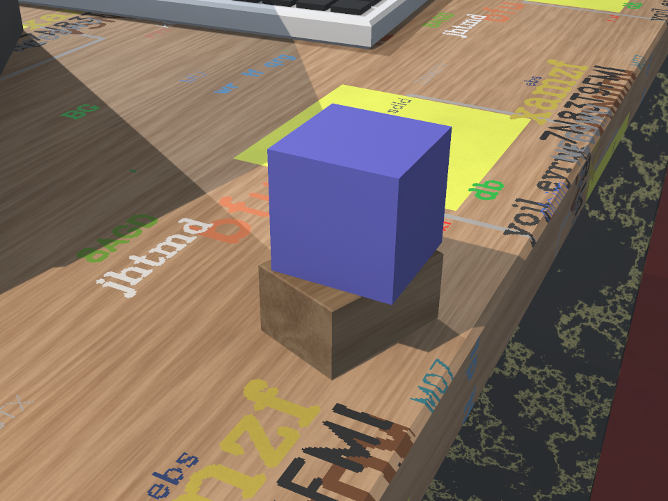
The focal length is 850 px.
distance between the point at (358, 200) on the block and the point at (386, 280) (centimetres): 2
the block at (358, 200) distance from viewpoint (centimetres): 18.3
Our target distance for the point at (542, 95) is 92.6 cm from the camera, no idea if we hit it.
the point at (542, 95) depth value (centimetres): 36.6
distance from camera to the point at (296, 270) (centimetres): 20.1
